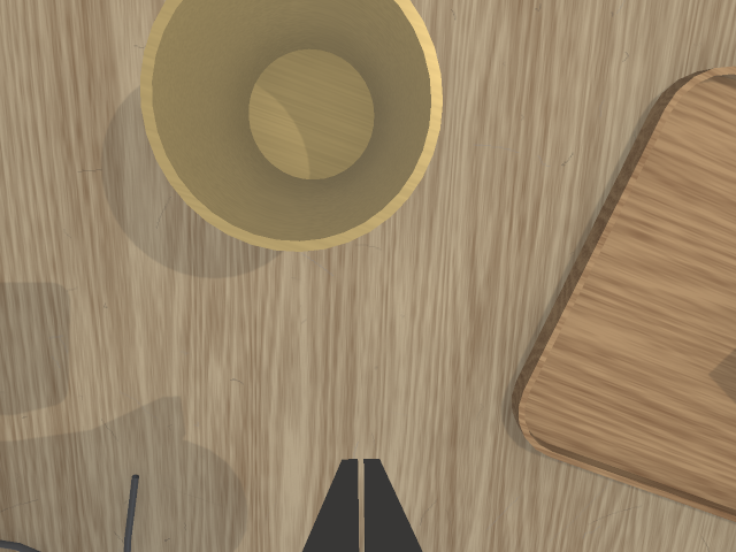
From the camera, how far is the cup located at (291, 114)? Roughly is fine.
21 cm.
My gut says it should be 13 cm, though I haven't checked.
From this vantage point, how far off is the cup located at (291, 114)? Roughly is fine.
21 cm.
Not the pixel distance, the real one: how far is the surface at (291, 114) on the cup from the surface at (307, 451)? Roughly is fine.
15 cm.
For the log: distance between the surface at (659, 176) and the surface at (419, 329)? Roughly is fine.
12 cm.
